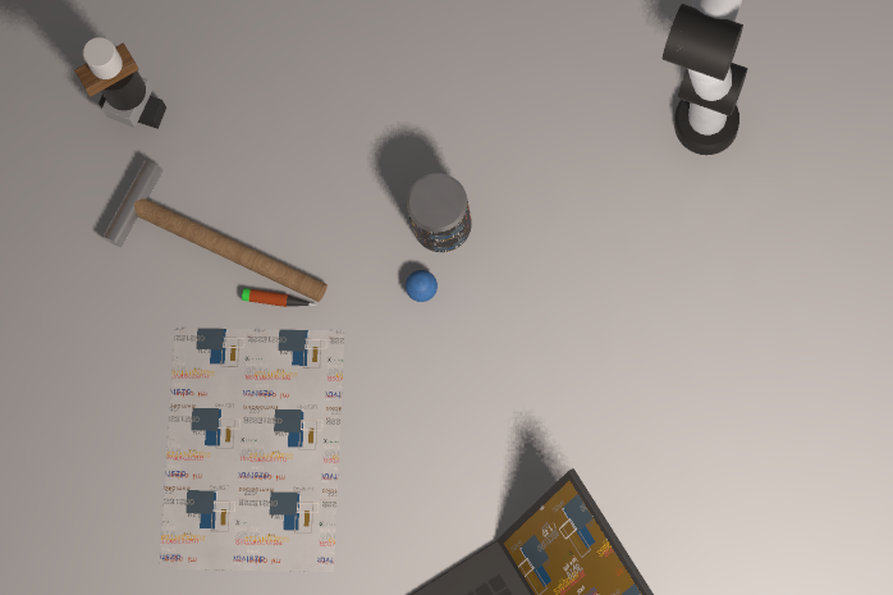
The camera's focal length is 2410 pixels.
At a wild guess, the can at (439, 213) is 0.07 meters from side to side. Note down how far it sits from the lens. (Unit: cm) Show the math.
True span ~ 6.9 cm
Opposite edges: (411, 220), (467, 205)
Span in pixels = sqrt((467 - 411)**2 + (220 - 205)**2) = 58 px
Distance = focal length * true span / span in pixels = 2410 * 6.9 / 58 = 286.7 cm
